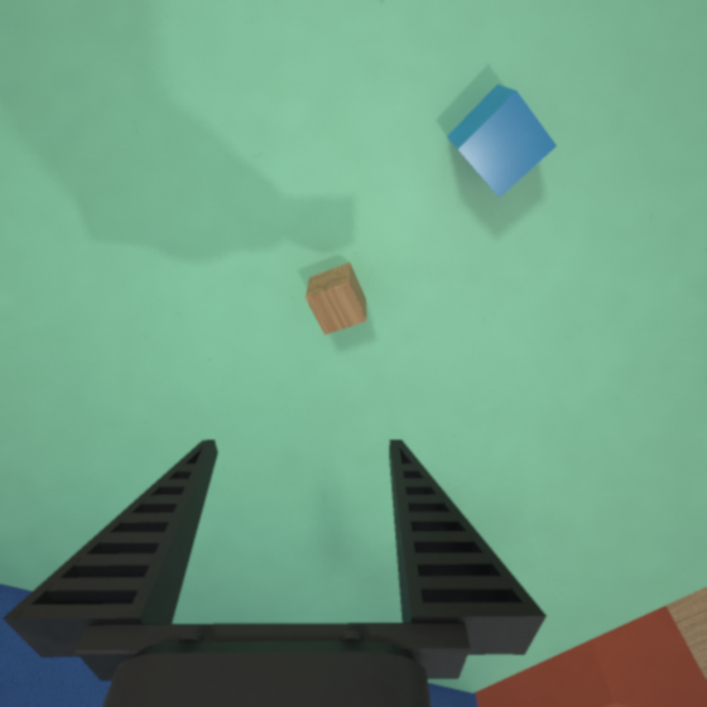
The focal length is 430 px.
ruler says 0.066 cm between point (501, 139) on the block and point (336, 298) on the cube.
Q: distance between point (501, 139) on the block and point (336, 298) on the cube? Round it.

Roughly 11 cm. The 0.066 cm figure must have the wrong number or unit.

